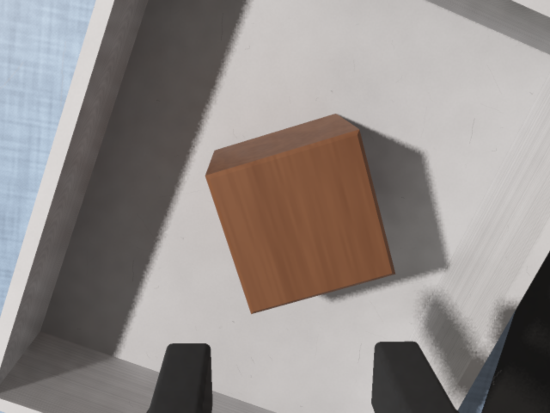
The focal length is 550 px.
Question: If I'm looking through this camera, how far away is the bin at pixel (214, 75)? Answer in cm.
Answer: 23cm

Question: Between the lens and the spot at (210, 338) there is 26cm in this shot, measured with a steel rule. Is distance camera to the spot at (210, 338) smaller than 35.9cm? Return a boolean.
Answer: true

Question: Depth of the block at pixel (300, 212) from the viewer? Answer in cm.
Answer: 18.9cm

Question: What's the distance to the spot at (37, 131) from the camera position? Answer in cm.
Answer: 23.3cm

